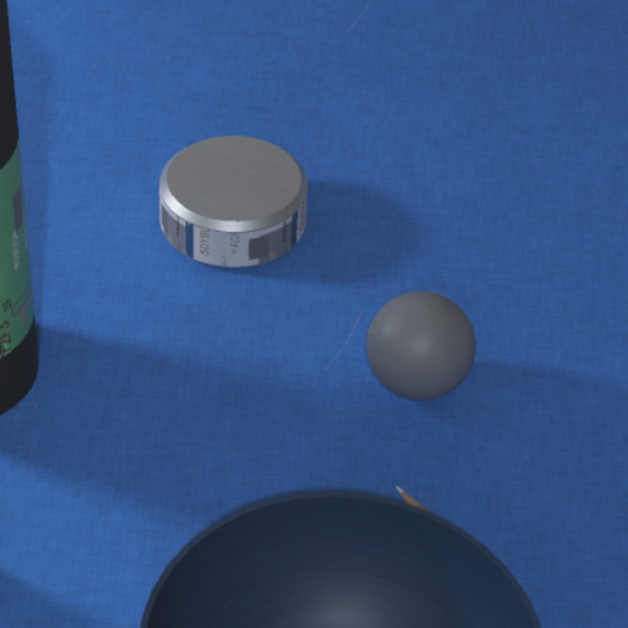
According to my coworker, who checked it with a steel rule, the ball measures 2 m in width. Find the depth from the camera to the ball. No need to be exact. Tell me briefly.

That's 35 inches.

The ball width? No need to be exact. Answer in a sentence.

I think there's been a mix-up: it looks like 2 inches, not 2 m.

